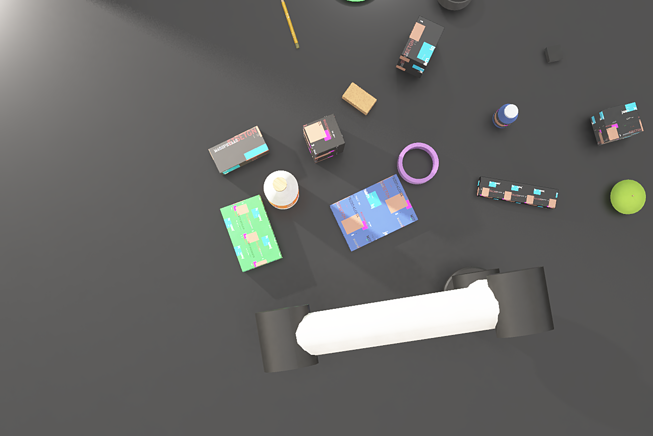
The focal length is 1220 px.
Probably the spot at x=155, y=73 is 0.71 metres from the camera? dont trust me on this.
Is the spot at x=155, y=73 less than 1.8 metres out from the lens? No.
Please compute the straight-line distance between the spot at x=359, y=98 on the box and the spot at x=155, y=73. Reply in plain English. Around 0.49 metres.
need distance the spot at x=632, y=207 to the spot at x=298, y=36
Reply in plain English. The distance is about 0.88 metres.
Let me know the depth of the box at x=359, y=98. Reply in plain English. That's 2.85 metres.
